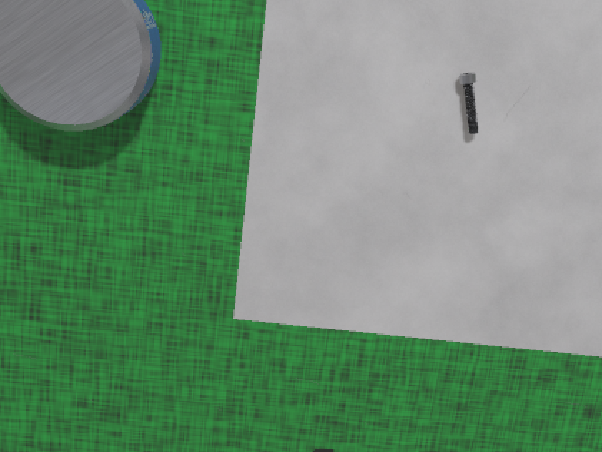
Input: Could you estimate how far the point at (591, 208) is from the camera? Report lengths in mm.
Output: Along the camera's viewing axis, the point at (591, 208) is 417 millimetres out.
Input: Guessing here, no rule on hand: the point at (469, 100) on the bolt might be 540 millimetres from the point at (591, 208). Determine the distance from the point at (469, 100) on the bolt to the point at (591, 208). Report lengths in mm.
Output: A string stretched from the point at (469, 100) on the bolt to the point at (591, 208) would measure 103 millimetres.
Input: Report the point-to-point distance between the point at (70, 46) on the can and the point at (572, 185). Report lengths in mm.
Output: The straight-line distance between the point at (70, 46) on the can and the point at (572, 185) is 293 millimetres.
